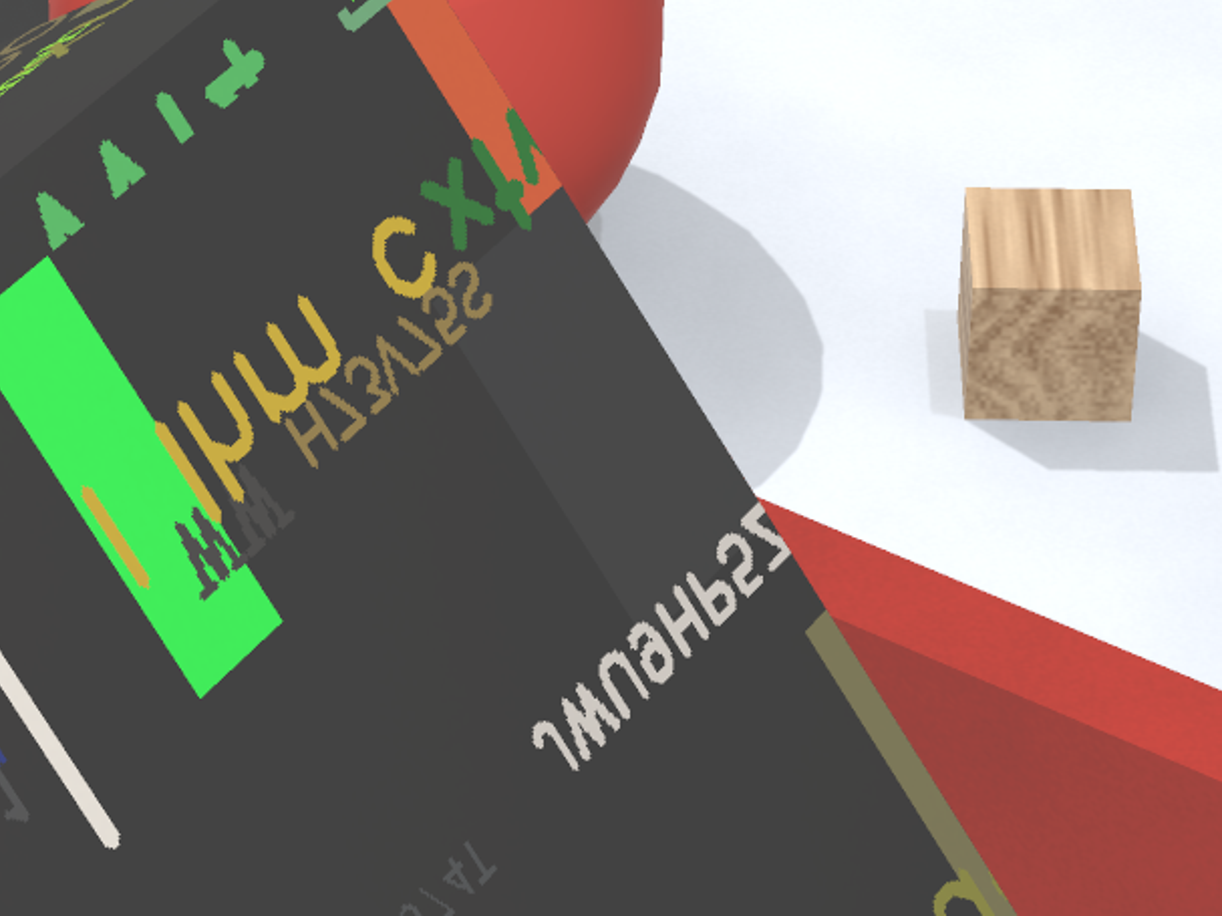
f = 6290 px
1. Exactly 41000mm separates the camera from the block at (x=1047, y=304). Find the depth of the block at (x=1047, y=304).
About 770mm, going by the photo. Is 41000mm a typo?
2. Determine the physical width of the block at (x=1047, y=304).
~22mm
